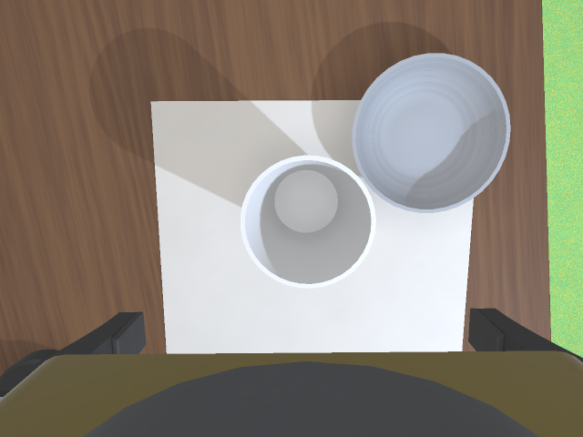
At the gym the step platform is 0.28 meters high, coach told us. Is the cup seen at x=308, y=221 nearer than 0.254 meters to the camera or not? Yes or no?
No
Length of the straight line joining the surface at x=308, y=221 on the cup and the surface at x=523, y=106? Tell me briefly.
That's roughly 0.2 meters.
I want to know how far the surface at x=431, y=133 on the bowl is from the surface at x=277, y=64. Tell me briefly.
About 0.138 meters apart.
